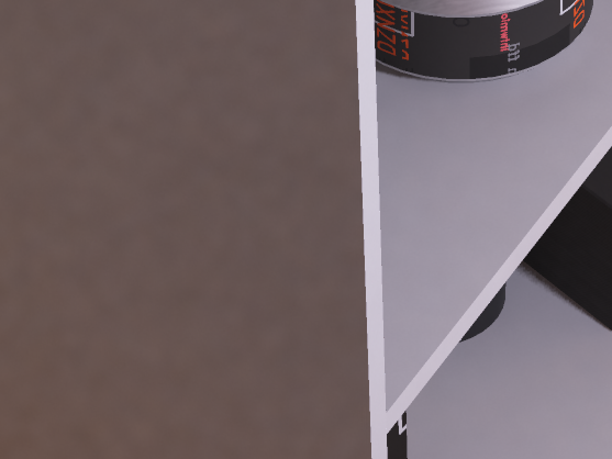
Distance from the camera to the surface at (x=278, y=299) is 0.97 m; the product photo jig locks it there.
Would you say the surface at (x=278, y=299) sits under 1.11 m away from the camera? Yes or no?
Yes.
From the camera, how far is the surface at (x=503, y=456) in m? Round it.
The surface at (x=503, y=456) is at a depth of 1.26 m.
